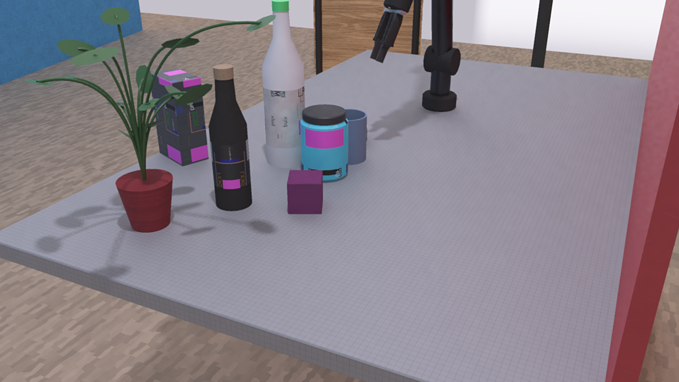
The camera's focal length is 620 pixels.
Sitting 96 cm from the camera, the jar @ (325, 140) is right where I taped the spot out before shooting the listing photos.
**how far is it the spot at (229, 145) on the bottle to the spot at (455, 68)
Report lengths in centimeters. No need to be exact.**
~62 cm

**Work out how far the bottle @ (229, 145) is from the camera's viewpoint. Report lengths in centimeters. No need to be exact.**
~86 cm

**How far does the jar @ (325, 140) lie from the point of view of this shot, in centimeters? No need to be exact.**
96 cm

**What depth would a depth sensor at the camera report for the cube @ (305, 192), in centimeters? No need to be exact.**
~88 cm

